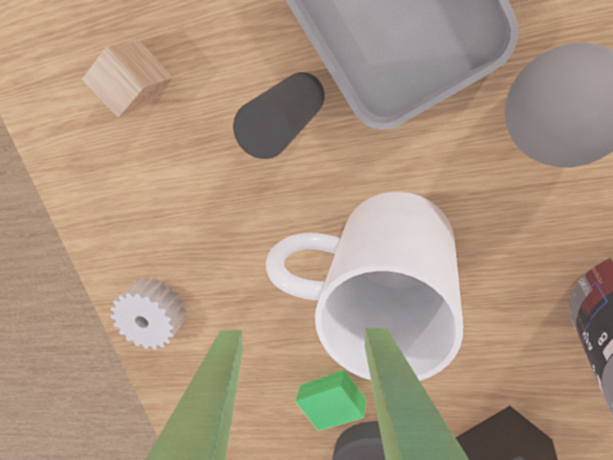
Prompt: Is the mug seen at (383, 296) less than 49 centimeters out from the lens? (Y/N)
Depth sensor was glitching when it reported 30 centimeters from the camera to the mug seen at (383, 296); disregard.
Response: Y.

